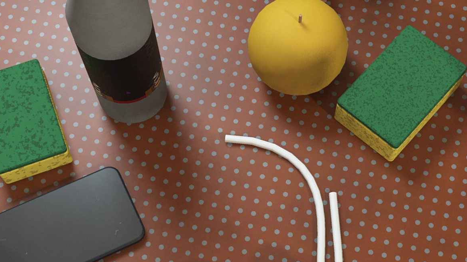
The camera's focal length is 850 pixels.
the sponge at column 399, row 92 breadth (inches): 2.6
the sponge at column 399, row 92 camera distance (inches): 27.6
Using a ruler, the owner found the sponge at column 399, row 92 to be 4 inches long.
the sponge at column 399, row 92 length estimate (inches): 4
